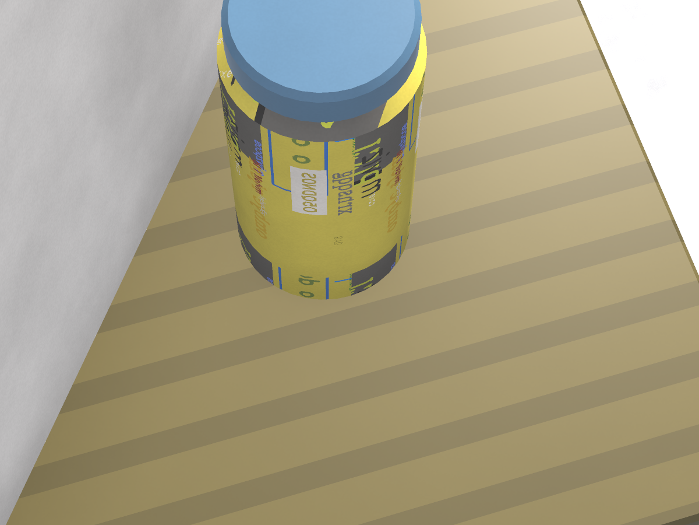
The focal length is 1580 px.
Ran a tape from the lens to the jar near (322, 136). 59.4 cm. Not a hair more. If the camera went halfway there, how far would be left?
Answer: 29.7 cm
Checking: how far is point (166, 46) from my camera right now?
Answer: 68.8 cm
